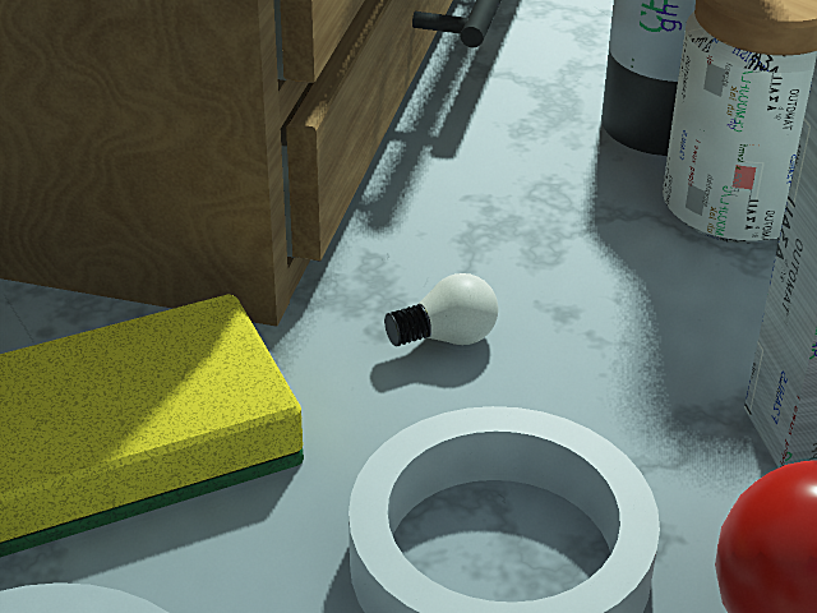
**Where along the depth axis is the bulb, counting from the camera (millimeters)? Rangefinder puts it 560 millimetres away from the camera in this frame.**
560 millimetres.

